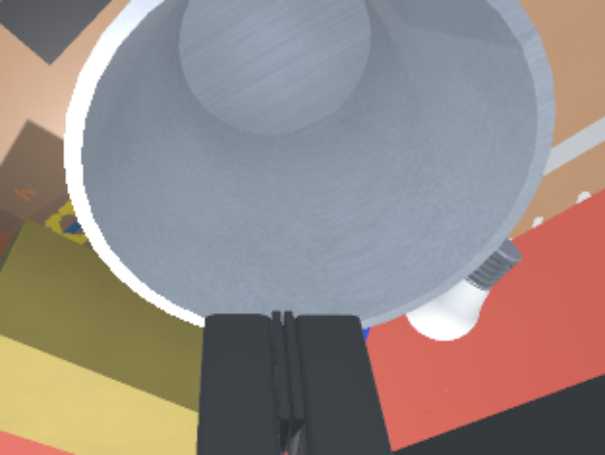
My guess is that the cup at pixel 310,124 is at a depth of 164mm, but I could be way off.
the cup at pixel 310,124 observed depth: 173mm
